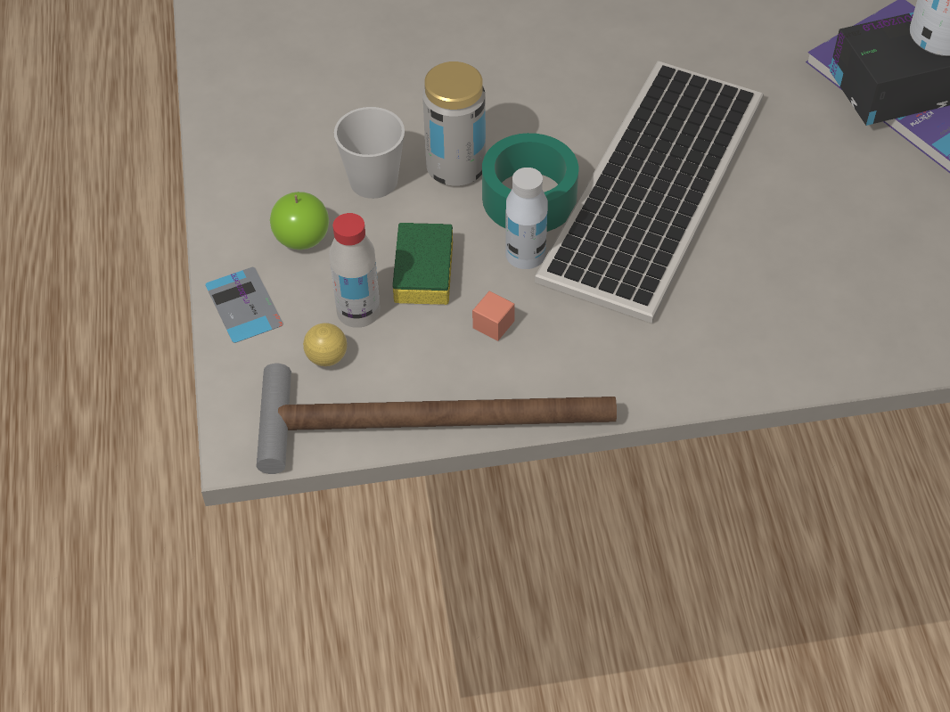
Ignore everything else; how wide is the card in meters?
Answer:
0.05
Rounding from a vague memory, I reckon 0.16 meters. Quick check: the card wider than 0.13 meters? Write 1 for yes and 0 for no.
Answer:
0
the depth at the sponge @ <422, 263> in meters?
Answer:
1.55
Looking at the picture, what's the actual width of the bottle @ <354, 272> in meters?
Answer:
0.04
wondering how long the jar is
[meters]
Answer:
0.13
